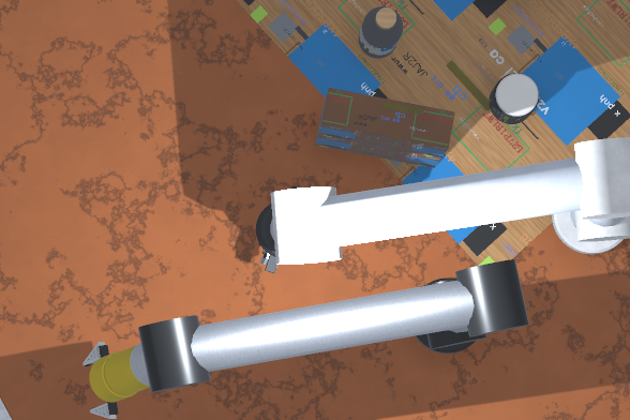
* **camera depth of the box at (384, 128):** 4.6 m
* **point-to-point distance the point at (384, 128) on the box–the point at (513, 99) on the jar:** 0.29 m
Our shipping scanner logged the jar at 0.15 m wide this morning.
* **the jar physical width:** 0.15 m
